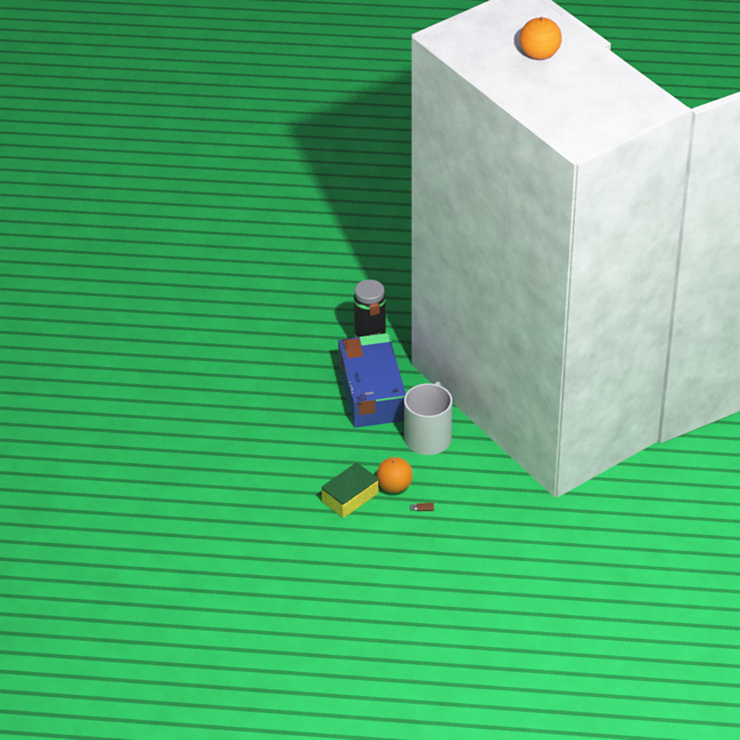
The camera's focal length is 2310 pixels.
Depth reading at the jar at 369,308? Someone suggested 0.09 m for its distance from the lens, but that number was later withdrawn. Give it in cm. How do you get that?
Actual span ≈ 5.9 cm
Edges: (353, 308), (384, 308)
Span in the image = 384 − 353 = 31 px
Depth = focal length × actual span ÷ span in the image = 2310 × 5.9 ÷ 31 = 439.6 cm
